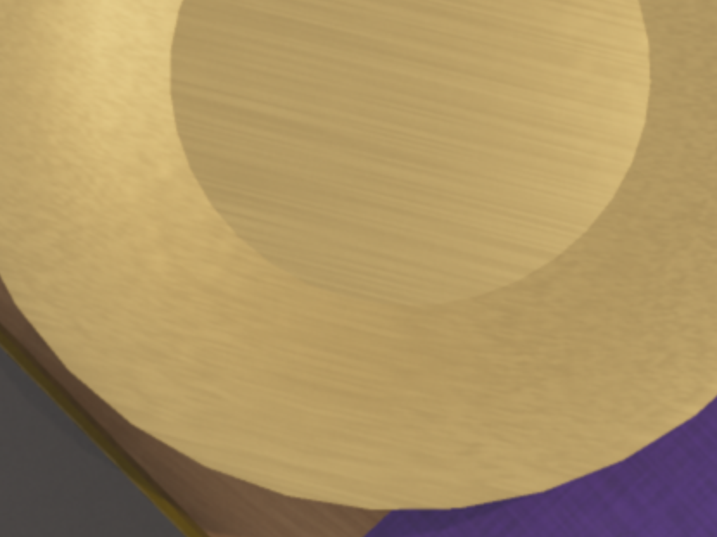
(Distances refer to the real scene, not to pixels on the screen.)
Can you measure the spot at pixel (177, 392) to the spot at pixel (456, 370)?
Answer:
About 2.4 inches.
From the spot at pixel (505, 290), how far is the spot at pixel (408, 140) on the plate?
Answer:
About 1.7 inches.
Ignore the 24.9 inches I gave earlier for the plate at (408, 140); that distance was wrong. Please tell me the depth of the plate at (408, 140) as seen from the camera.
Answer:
About 8.7 inches.
